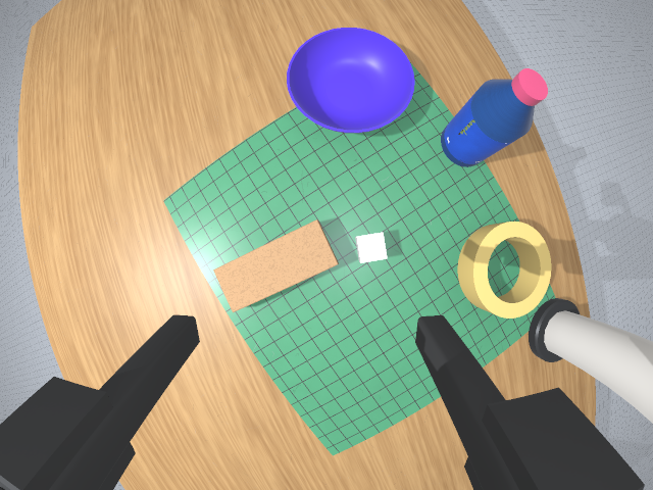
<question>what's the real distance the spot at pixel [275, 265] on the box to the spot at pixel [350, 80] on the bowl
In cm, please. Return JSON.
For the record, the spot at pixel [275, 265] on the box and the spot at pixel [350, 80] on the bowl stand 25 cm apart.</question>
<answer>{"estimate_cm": 25}</answer>
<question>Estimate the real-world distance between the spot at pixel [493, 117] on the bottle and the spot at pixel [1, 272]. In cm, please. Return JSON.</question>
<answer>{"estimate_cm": 258.3}</answer>
